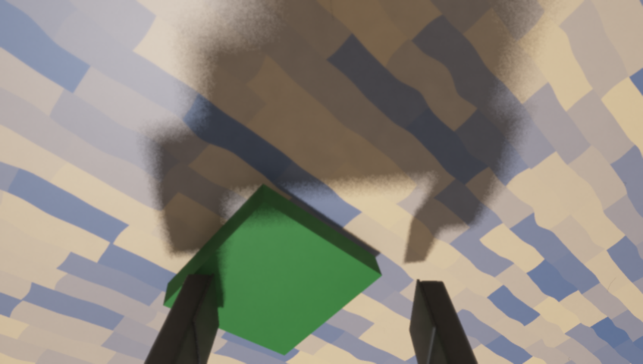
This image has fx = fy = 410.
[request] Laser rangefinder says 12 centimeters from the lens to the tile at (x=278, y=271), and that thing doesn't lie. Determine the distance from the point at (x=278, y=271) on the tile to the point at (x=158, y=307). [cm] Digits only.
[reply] 4.5
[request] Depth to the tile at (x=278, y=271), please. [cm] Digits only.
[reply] 12
